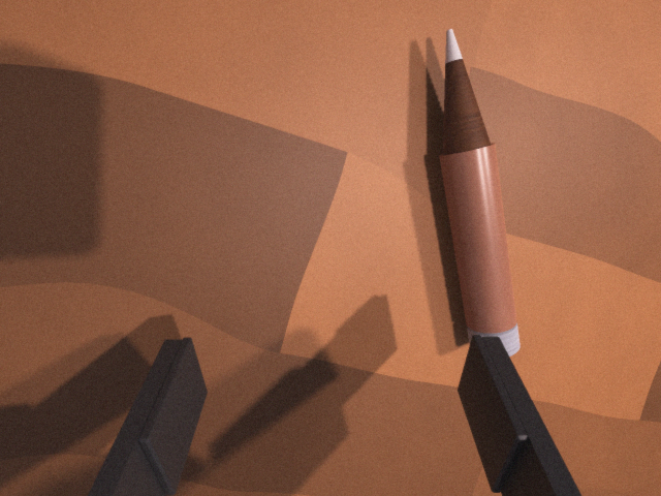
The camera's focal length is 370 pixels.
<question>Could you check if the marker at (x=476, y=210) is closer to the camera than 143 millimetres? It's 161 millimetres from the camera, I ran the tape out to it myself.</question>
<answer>No.</answer>
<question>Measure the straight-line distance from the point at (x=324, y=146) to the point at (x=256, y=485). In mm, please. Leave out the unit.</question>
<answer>163</answer>
